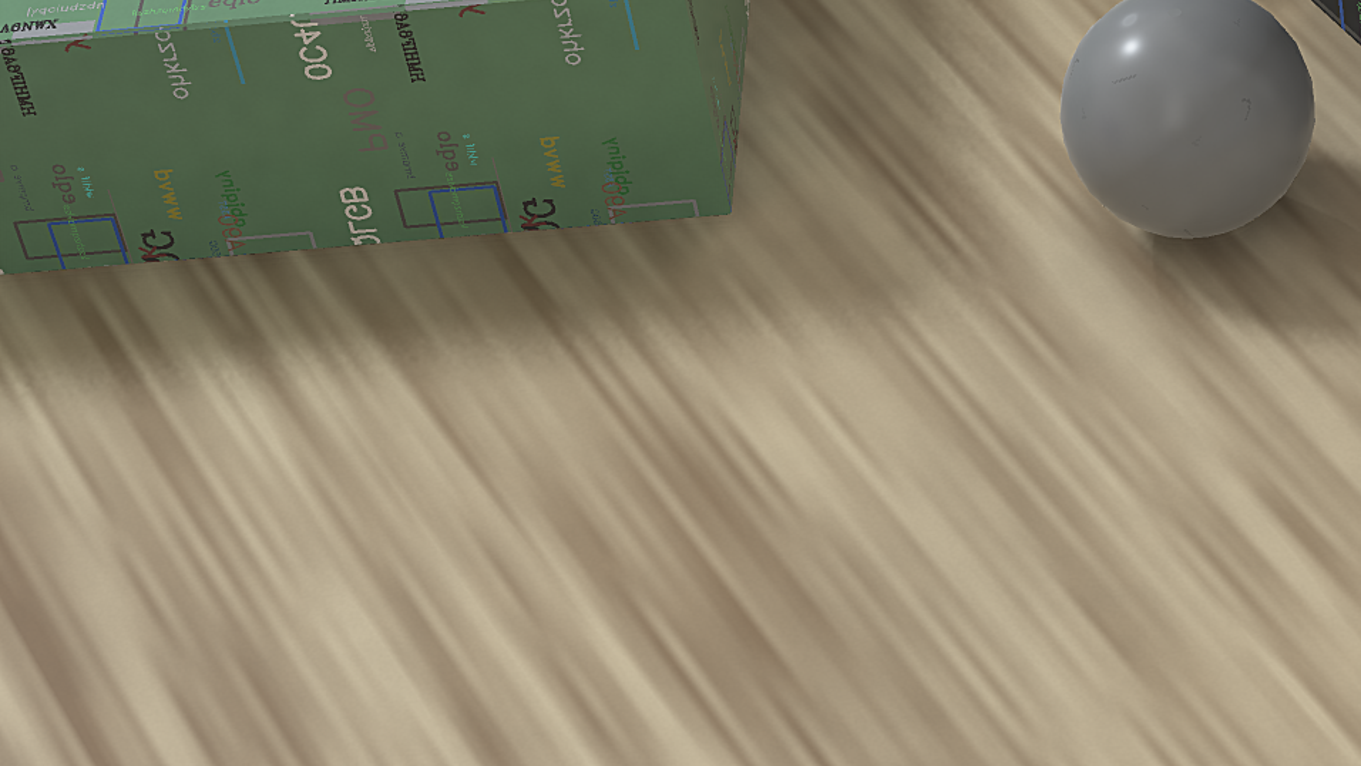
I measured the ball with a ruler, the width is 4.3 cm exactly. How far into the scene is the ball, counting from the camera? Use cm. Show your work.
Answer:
Actual span ≈ 4.3 cm (as stated)
Opposite edges: (1098, 20), (1277, 199)
Span in pixels = √((1277 - 1098)² + (199 - 20)²) = 253 px
Focal length ≈ 4680 px
Depth = focal length · actual span / span in pixels = 4680 · 4.3 / 253 = 79.5 cm
